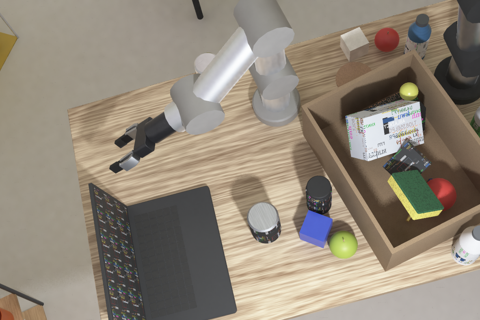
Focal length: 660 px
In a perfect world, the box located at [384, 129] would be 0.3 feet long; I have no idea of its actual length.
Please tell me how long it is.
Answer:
It's about 0.6 feet long.
